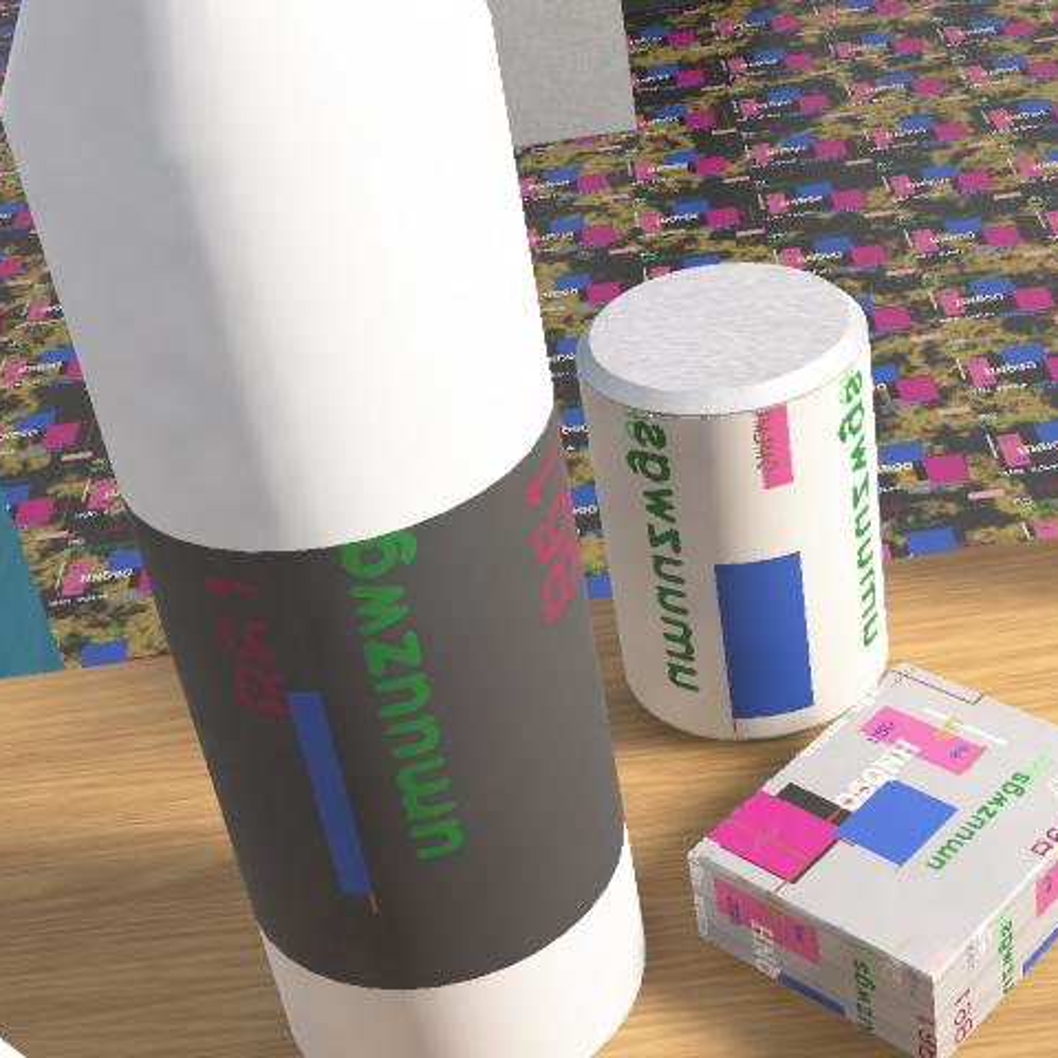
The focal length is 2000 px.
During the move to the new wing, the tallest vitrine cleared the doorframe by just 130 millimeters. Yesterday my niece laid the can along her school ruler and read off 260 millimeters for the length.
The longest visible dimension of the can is 260 millimeters.
